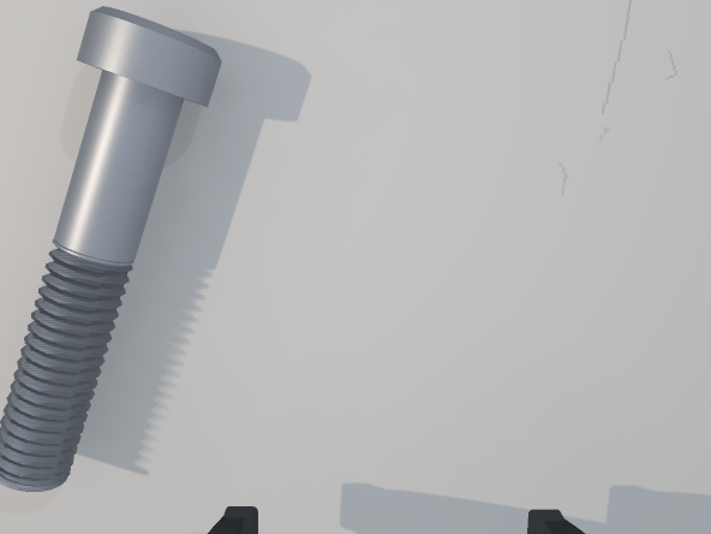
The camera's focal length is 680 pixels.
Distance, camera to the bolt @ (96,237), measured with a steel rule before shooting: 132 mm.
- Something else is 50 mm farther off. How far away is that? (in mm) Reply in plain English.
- It works out to 182 mm.
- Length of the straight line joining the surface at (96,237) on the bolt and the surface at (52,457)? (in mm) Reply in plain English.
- I get 48 mm.
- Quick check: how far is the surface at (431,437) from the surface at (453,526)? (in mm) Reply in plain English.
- I get 23 mm.
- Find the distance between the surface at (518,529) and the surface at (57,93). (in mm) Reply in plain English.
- 147 mm
